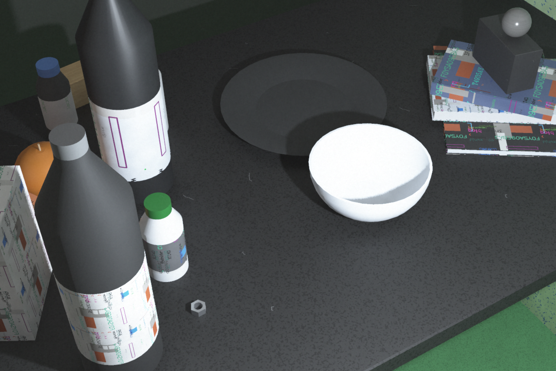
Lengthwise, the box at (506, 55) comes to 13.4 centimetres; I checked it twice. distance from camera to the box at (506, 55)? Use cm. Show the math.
True size: about 13.4 cm, as given
Edges: (477, 25), (534, 82)
Apparent size = sqrt((534 - 477)^2 + (82 - 25)^2) = 81 px
Focal length: about 800 px
Distance from the camera = focal length * true size / apparent size = 800 * 13.4 / 81 = 132.3 cm
